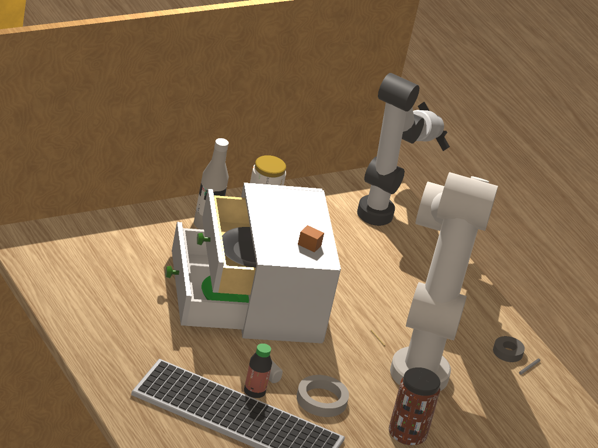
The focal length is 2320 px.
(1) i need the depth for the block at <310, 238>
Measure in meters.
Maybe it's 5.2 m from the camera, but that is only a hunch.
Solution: 5 m
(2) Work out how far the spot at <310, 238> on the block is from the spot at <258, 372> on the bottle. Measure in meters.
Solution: 0.3 m
